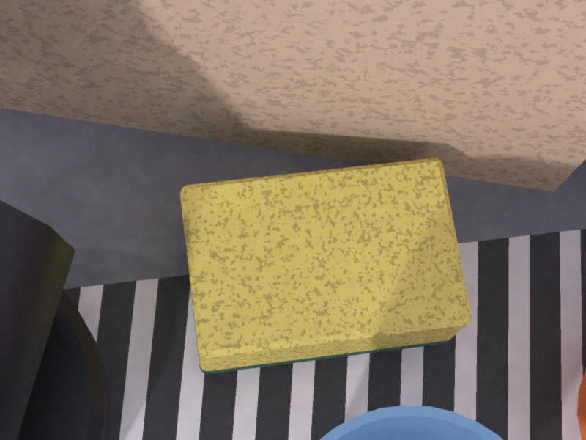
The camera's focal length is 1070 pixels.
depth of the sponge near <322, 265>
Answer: roughly 37.9 cm
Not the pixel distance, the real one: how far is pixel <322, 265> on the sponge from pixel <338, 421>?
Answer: roughly 6.5 cm
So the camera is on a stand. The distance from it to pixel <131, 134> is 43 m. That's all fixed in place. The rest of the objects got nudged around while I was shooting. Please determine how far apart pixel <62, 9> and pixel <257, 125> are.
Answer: roughly 9.7 cm
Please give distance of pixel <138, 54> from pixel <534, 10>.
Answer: roughly 13.5 cm
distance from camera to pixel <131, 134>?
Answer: Roughly 43 cm. The 43 m figure must have the wrong number or unit.
